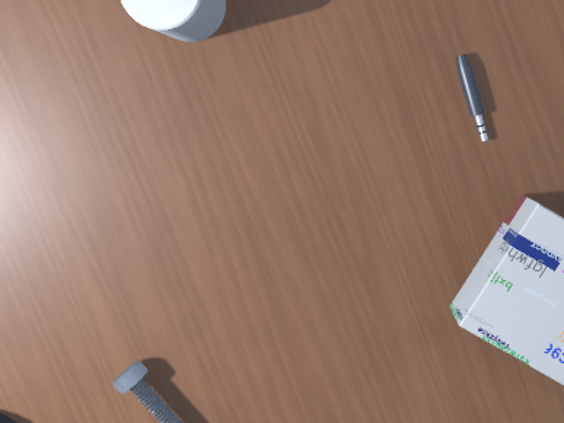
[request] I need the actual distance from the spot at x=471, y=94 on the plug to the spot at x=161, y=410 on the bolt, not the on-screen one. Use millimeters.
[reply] About 239 millimeters
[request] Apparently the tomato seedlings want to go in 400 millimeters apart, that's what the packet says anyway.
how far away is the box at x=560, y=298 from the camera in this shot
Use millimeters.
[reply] About 314 millimeters
